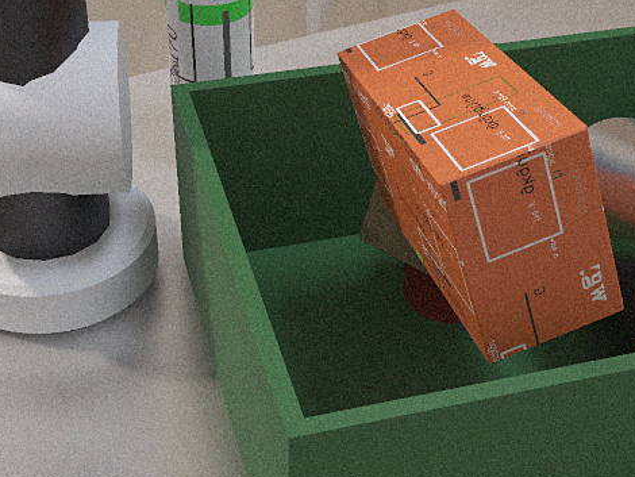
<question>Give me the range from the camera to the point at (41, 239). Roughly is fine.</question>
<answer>Roughly 67 centimetres.</answer>
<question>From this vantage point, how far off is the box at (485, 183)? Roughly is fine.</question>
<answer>Roughly 48 centimetres.</answer>
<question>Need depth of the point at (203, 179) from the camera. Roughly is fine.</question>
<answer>Roughly 60 centimetres.</answer>
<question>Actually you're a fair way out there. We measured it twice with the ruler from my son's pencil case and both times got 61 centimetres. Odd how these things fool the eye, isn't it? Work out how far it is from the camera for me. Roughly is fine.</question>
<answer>61 centimetres.</answer>
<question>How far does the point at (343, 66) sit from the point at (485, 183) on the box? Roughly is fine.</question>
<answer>Roughly 15 centimetres.</answer>
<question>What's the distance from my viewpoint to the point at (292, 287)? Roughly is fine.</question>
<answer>Roughly 73 centimetres.</answer>
